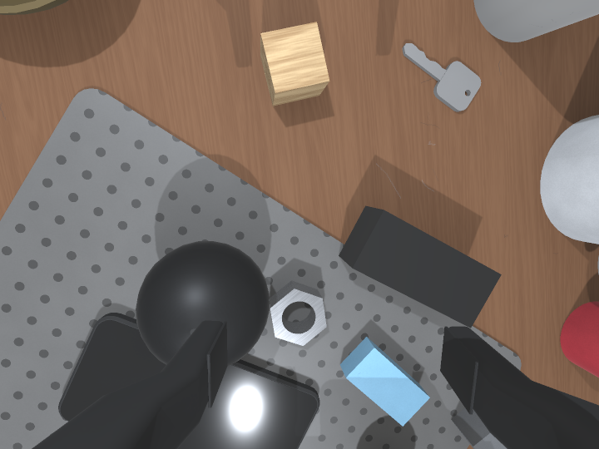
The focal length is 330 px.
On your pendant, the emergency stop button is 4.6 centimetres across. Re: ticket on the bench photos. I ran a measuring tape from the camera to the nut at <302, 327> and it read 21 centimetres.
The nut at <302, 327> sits 21 centimetres from the camera.
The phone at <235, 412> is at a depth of 21.3 centimetres.
